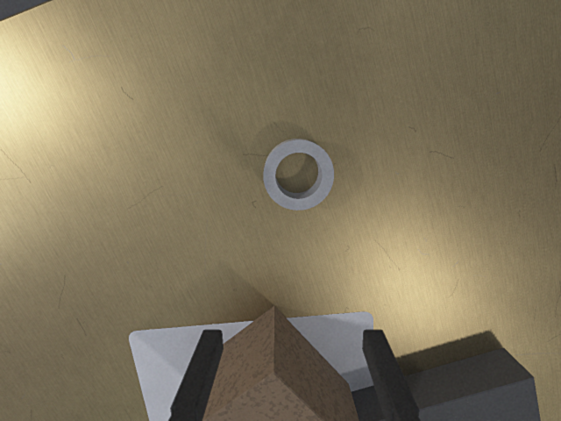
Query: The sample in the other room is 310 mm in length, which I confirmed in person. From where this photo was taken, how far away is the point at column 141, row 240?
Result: about 245 mm
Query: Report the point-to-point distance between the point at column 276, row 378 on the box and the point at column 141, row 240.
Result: about 142 mm
